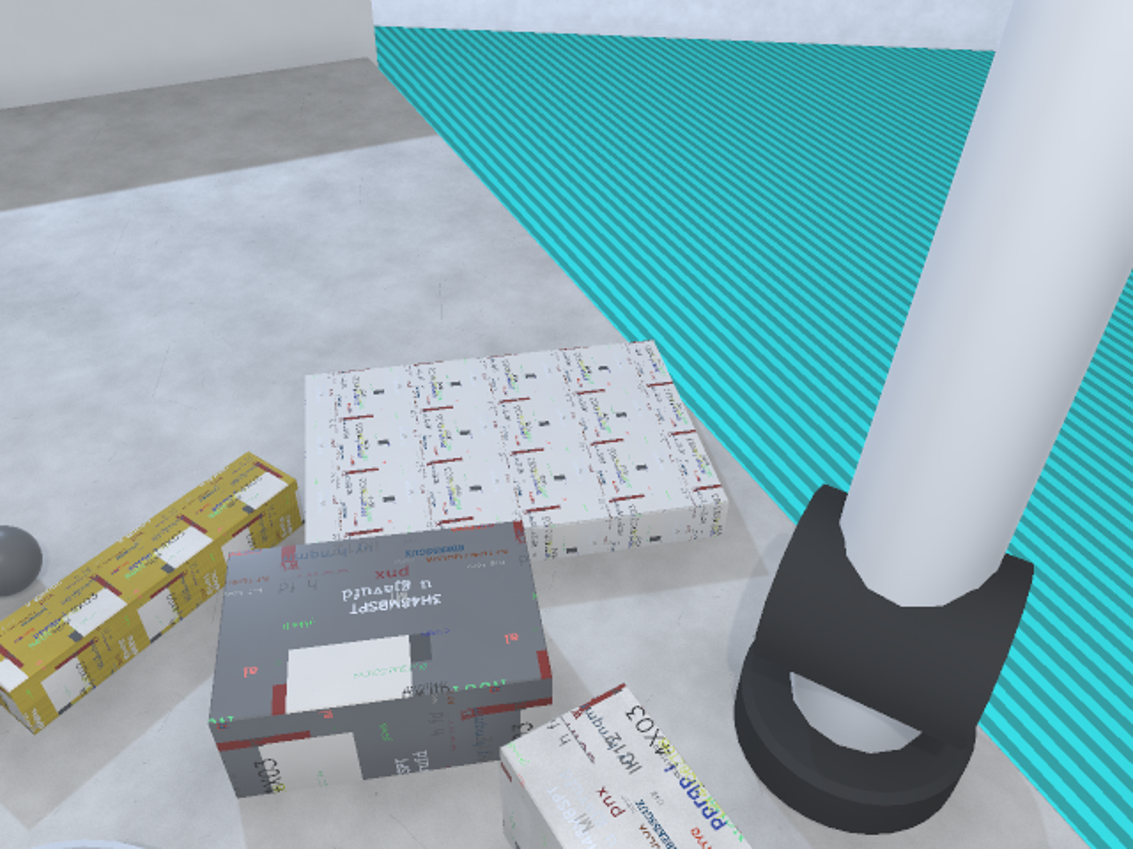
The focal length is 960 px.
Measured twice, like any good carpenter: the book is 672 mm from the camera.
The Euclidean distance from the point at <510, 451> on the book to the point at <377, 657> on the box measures 214 mm.
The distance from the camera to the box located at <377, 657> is 492 mm.
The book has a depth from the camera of 672 mm.
